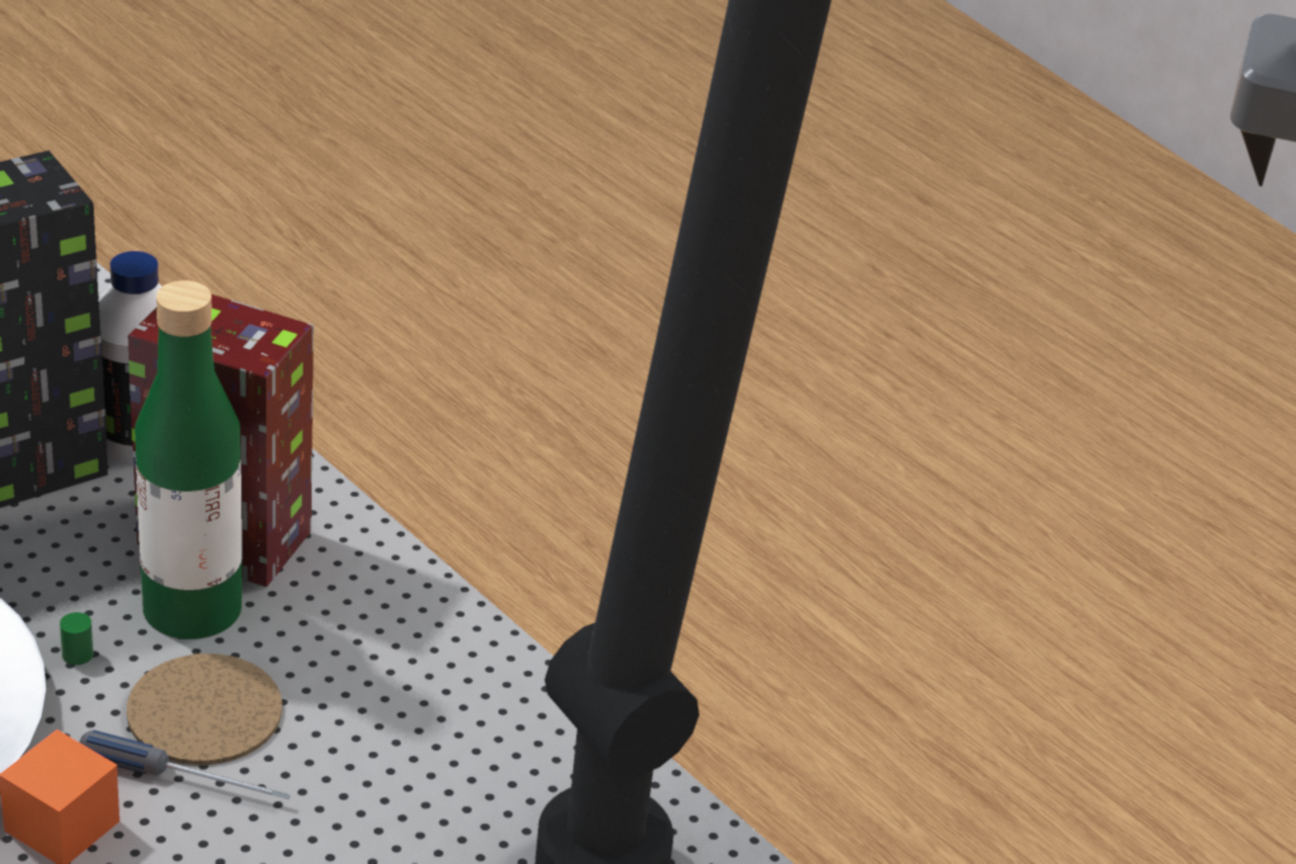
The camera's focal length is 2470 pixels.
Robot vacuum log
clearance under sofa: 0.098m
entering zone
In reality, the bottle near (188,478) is 0.06m wide.
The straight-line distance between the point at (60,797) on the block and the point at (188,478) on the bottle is 0.2m.
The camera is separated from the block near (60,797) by 1.32m.
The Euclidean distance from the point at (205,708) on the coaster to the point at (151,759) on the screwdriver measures 0.06m.
